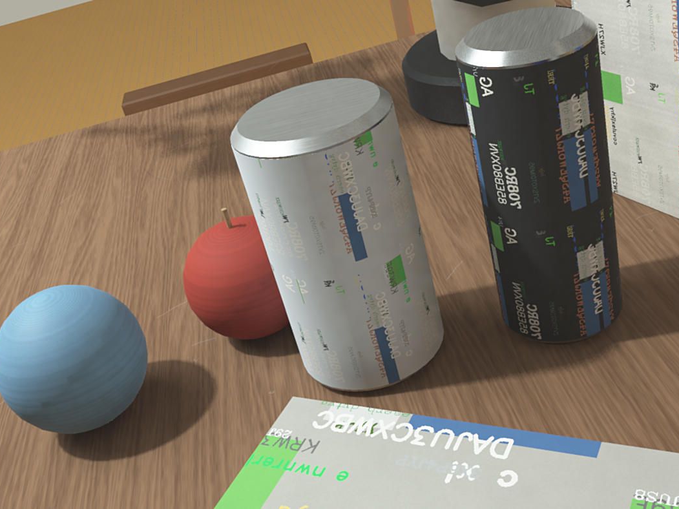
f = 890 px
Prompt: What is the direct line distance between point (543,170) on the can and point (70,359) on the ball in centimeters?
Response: 20.7 cm

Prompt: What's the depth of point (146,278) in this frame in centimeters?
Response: 52.2 cm

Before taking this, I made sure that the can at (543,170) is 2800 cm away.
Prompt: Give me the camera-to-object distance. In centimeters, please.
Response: It looks closer to 33.5 cm, so I'd double-check that 2800 cm.

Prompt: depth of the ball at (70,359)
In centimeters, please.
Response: 37.2 cm

